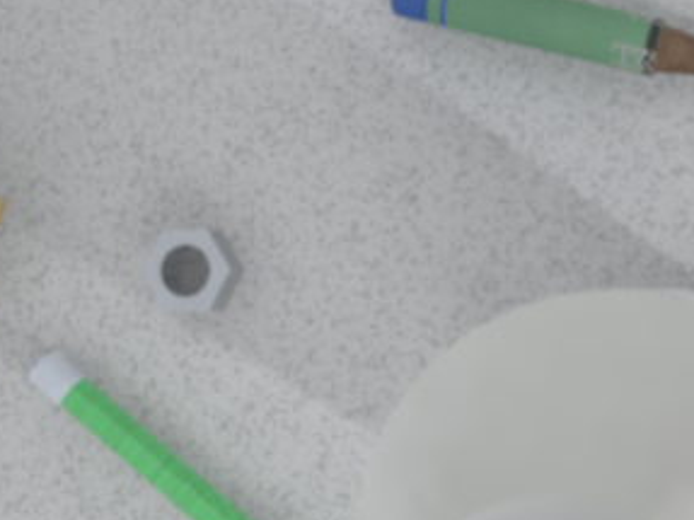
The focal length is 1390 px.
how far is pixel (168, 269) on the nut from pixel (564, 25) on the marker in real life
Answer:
I get 11 centimeters.
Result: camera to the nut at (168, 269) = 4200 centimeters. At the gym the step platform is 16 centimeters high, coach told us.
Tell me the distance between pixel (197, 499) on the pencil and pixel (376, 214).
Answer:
Roughly 7.8 centimeters in a straight line.
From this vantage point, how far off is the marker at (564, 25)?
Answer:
Estimated at 30.2 centimeters.
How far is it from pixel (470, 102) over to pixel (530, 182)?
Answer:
2.4 centimeters
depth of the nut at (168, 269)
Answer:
Roughly 33.4 centimeters. The 4200 centimeters figure must have the wrong number or unit.
